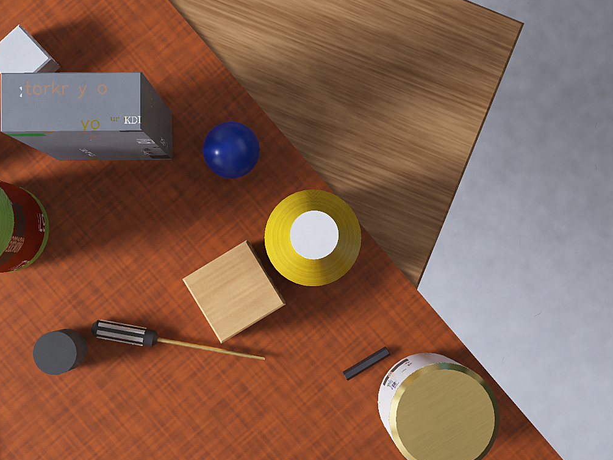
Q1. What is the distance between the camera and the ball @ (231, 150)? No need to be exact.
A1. The ball @ (231, 150) sits about 33 inches away.

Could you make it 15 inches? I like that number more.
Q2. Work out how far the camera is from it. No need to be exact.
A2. 33 inches or so.

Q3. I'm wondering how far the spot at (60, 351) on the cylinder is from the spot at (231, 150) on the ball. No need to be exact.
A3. About 8 inches, straight-line.

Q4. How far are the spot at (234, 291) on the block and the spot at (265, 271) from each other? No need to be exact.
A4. They're about 1 inch apart.

